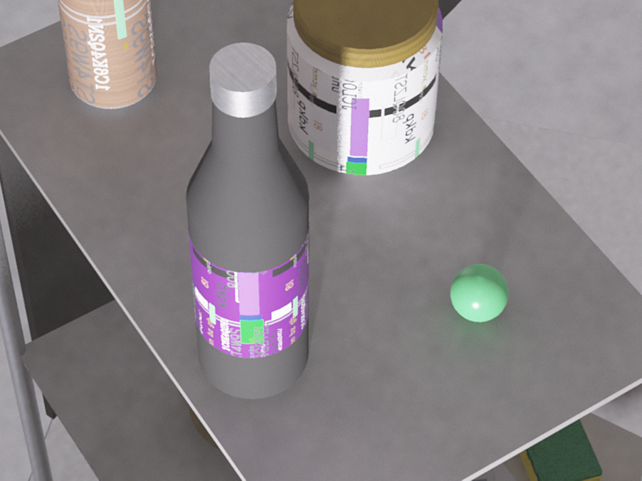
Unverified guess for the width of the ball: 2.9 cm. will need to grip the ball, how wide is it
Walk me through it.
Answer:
Distance from the camera: about 104.8 cm
Edge pixels: (450, 292), (507, 292)
Size in pixels = 507 - 450 = 57 px
Focal length: about 1940 px
Real size = distance from the camera * size in pixels / focal length = 104.8 * 57 / 1940 = 3.1 cm
